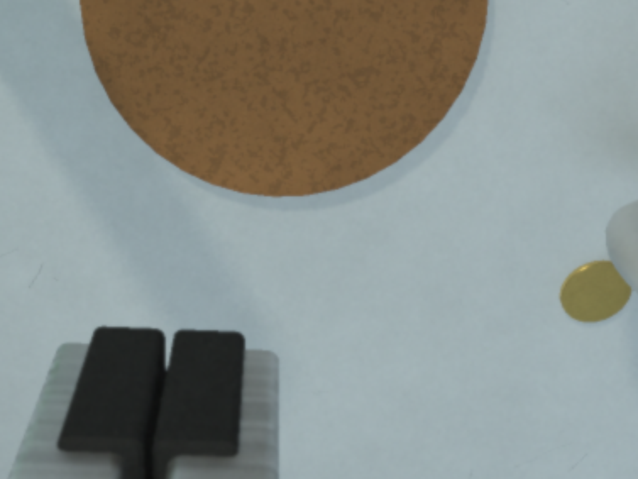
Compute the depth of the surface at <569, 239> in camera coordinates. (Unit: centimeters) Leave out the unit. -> 24.9
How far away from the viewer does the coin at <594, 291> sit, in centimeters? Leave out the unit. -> 25.6
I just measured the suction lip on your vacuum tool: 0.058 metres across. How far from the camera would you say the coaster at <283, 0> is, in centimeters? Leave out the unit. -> 20.3
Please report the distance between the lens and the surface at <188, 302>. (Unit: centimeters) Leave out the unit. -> 24.9
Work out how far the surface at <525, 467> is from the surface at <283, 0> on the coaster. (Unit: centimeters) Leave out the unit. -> 18.5
